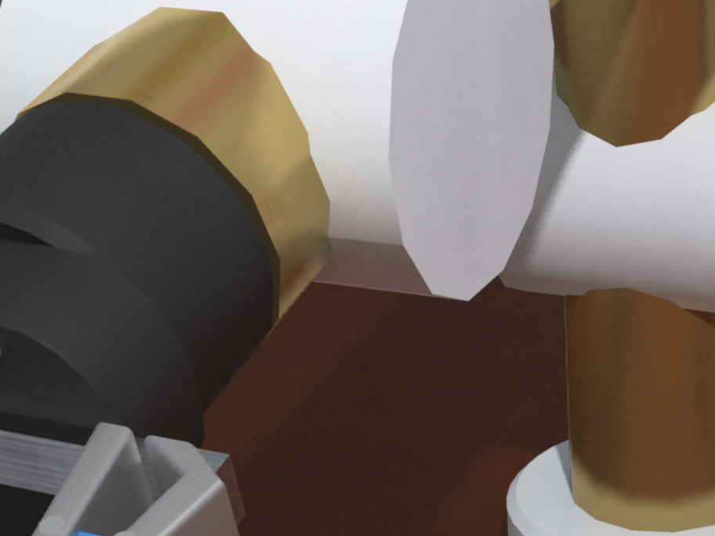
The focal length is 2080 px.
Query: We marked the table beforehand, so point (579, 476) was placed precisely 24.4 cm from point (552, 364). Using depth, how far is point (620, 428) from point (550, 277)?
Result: about 7.2 cm
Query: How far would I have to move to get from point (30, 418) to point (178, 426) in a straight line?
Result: about 3.2 cm
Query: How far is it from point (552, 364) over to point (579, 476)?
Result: 24.4 cm
